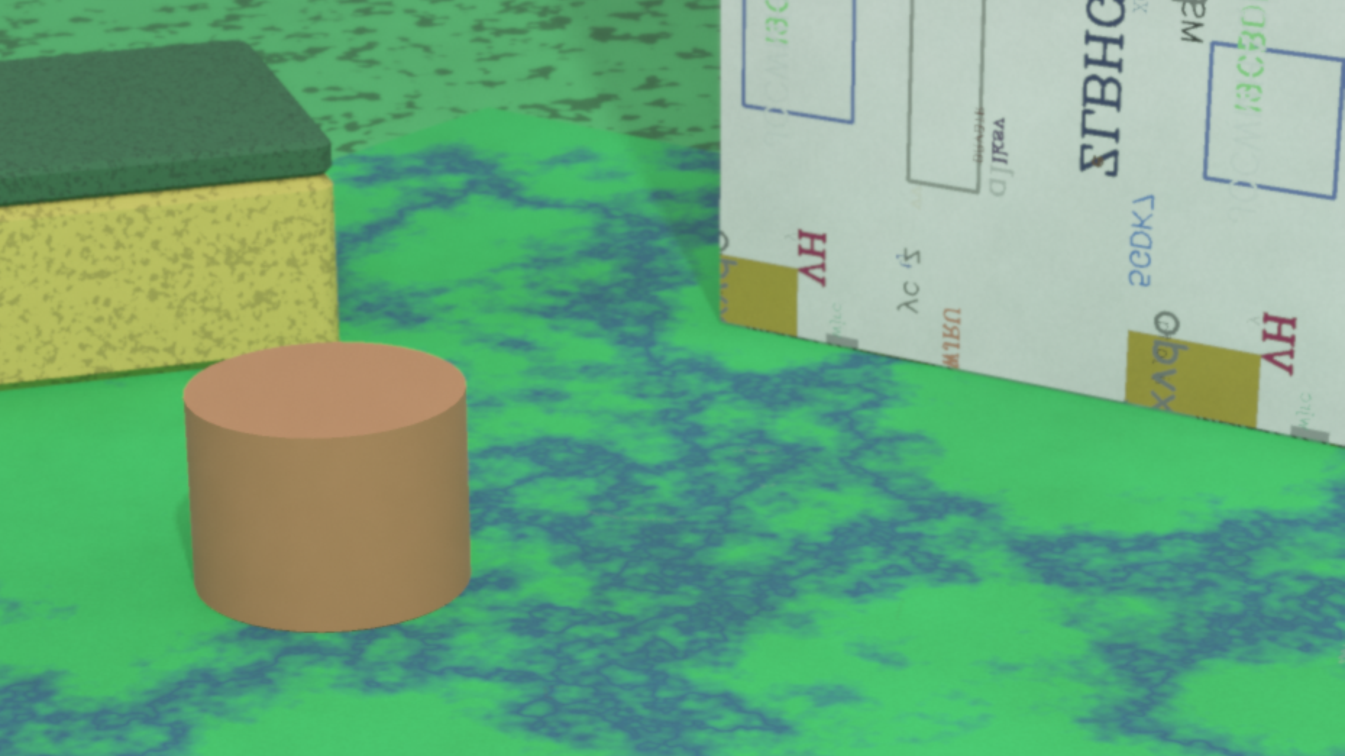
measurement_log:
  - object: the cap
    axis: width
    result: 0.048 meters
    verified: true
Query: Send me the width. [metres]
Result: 0.048
